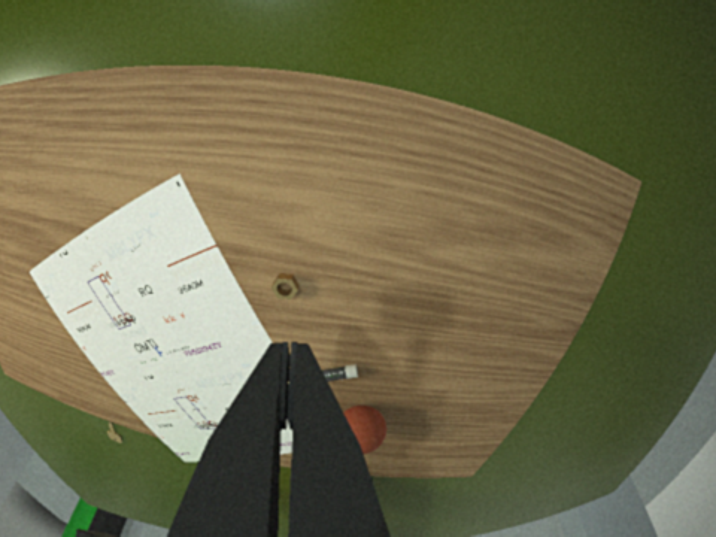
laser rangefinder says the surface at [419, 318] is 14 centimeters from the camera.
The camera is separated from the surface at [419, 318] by 14 centimeters.
